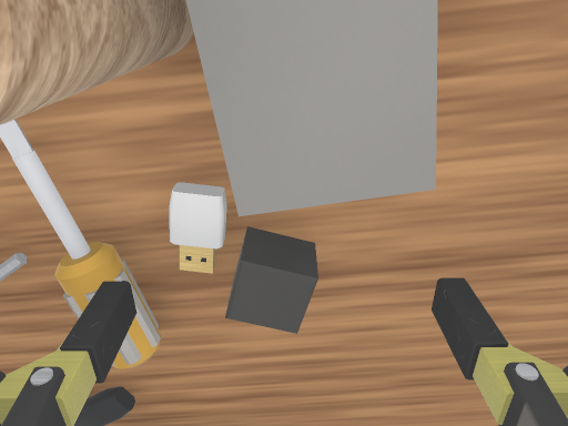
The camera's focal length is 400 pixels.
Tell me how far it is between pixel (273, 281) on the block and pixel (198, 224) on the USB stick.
3.1 cm
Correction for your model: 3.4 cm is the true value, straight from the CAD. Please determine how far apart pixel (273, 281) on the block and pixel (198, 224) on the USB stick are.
3.4 cm
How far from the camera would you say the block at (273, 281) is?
13.4 cm
